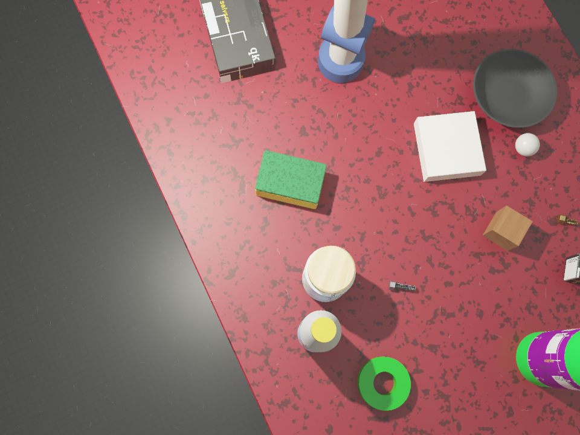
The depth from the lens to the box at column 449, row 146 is 91.9 cm.
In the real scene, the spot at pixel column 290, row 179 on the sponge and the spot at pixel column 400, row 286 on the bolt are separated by 22.2 cm, point to point.
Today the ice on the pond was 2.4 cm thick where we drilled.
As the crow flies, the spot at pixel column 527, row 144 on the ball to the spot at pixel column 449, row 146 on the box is 11.6 cm.
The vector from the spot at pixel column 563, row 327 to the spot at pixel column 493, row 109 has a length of 34.3 cm.
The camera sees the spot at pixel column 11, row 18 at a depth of 170.6 cm.
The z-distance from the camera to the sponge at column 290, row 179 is 88.9 cm.
